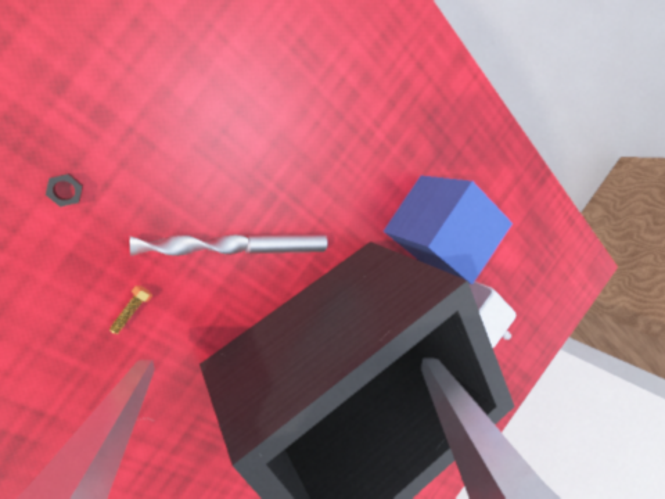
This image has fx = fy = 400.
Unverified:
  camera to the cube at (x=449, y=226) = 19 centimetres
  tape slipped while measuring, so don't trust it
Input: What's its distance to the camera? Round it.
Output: roughly 17 centimetres
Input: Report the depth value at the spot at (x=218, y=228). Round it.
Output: roughly 15 centimetres
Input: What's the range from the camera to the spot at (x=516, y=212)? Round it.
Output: roughly 23 centimetres
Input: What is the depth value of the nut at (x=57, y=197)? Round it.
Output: roughly 12 centimetres
